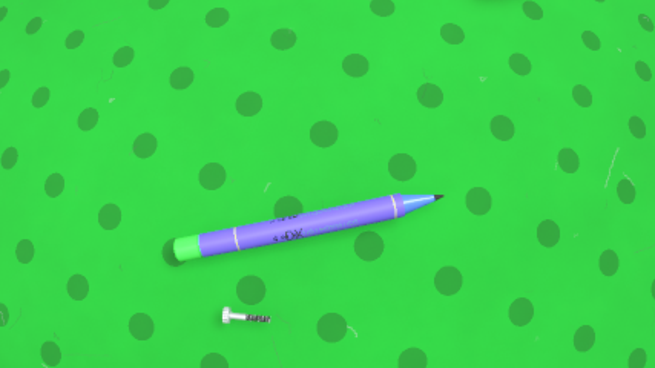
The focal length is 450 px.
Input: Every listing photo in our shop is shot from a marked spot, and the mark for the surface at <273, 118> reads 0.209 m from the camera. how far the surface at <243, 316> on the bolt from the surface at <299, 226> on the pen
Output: I get 0.046 m.
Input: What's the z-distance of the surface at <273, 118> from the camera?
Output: That's 0.209 m.
